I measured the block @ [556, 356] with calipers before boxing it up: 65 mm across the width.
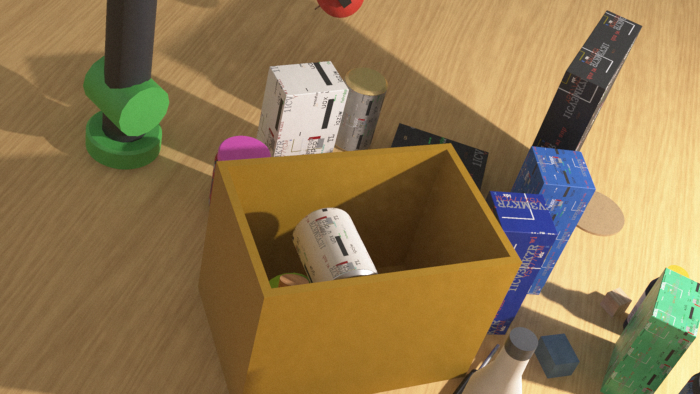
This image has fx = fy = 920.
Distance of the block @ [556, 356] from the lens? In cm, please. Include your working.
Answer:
Actual size = 6.5 cm (from the question)
Edge pixels: (540, 363), (572, 347)
Size in pixels = √((572 - 540)² + (363 - 347)²) = 36 px
Distance = focal length · actual size / size in pixels = 920 · 6.5 / 36 = 166.1 cm
